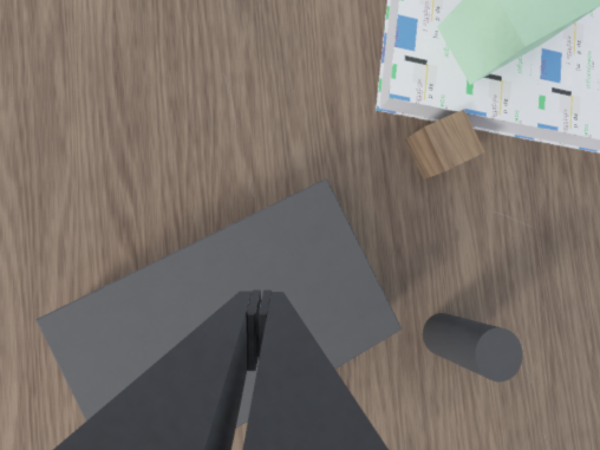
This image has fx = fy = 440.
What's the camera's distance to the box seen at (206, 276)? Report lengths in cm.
22.9cm
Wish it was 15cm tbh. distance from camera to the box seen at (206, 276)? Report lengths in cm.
22.9cm
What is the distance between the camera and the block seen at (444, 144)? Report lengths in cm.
27.3cm
